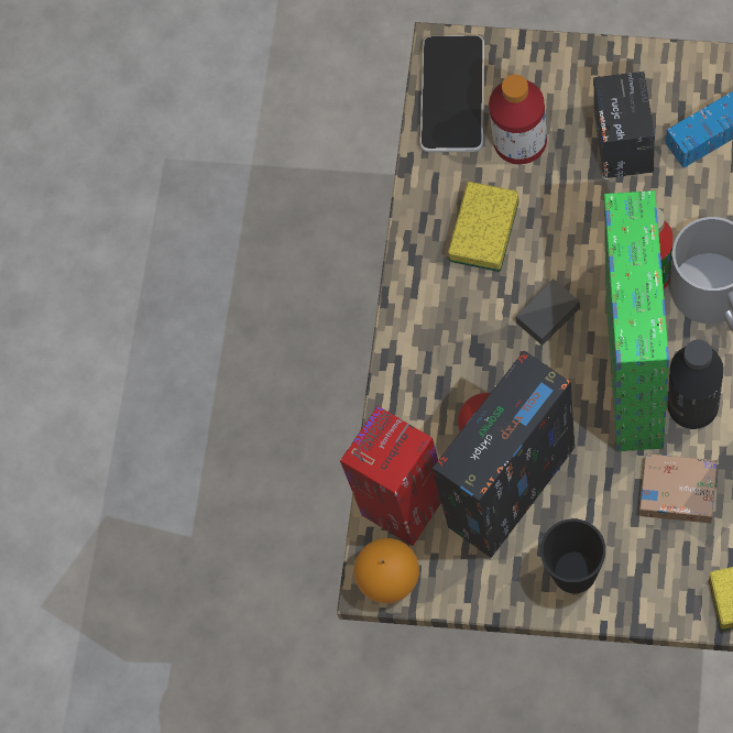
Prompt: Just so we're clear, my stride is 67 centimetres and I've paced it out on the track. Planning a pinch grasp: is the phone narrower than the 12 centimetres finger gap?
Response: Yes

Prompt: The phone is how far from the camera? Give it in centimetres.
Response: About 255 centimetres

